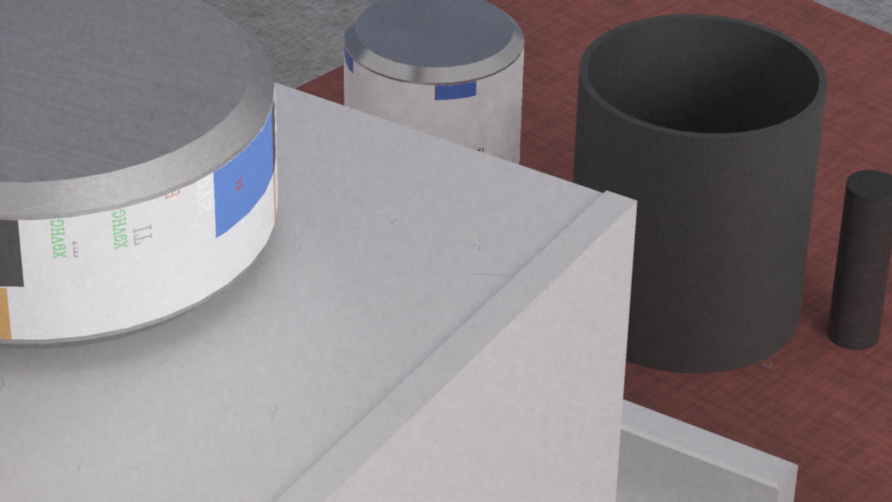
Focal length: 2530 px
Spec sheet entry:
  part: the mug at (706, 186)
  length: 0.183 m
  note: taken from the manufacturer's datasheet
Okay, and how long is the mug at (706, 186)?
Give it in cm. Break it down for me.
Physical size ≈ 18.3 cm (given)
No estimate is needed, so the answer is 18.3 cm.
